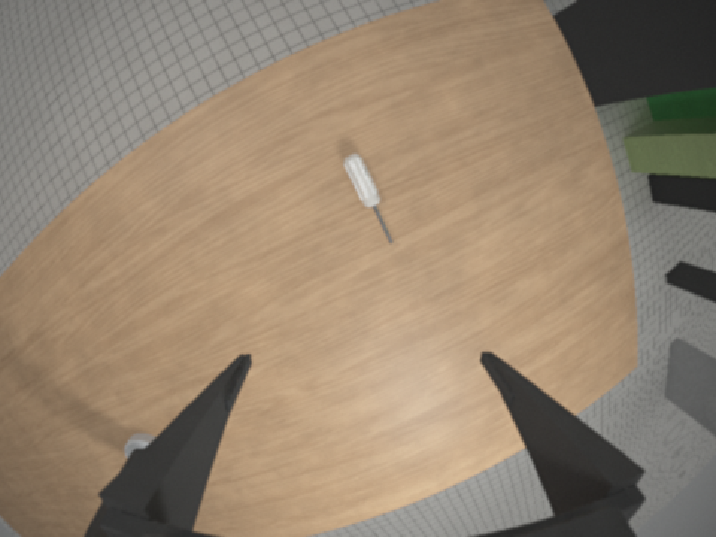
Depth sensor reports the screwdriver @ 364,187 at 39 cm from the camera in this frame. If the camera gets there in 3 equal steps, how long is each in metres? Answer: 0.13
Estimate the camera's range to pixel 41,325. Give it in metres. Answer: 0.402
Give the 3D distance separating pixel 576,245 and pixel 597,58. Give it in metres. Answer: 0.907
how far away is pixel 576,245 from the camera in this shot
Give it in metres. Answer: 0.463
